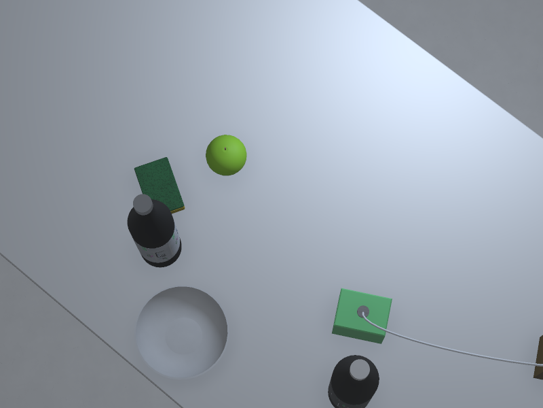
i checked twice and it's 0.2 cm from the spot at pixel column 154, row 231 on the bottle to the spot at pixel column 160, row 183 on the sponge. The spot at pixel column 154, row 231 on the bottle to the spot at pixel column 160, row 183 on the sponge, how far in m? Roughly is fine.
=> 0.2 cm can't be right. It looks like about 0.2 metres.
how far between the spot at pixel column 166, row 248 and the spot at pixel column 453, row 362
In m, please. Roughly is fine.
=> 0.5 metres
